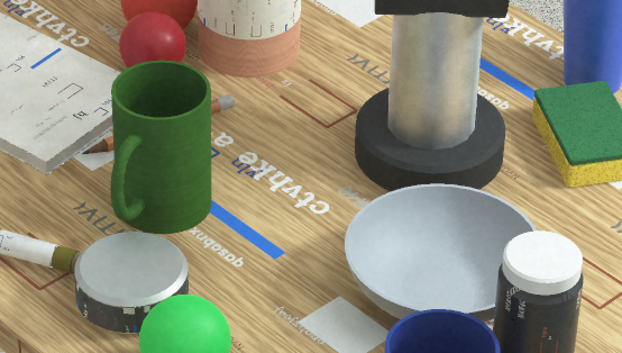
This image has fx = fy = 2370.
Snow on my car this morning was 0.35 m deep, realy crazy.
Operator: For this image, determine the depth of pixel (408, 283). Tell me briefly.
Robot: About 1.82 m.
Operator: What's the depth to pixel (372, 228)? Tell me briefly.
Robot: About 1.83 m from the camera.
